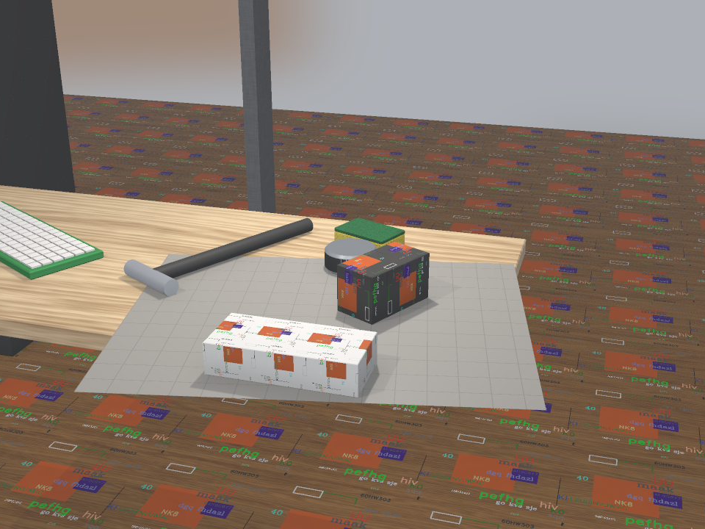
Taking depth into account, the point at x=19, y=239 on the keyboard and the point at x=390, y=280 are 67 centimetres apart.
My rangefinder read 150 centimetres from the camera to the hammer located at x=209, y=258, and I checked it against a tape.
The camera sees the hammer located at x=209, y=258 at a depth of 150 centimetres.
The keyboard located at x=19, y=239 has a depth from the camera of 158.1 centimetres.
